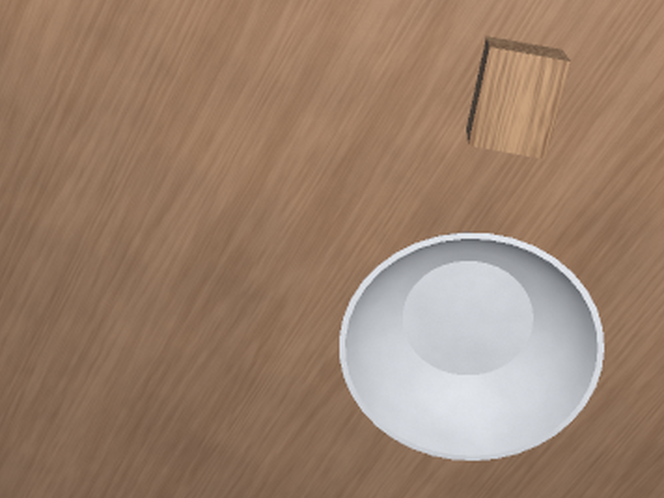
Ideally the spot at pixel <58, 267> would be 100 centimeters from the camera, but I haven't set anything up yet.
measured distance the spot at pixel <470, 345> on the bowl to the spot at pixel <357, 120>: 13.6 centimeters
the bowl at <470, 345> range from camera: 43.7 centimeters
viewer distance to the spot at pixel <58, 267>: 45.2 centimeters
